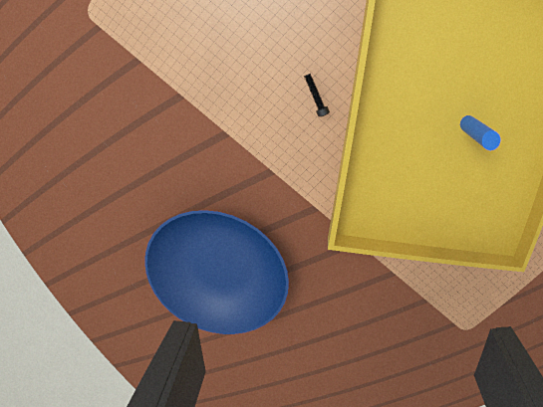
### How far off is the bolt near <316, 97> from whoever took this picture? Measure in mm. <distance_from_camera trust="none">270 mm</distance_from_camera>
Approximately 374 mm.

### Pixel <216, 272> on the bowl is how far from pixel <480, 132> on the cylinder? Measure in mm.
Around 331 mm.

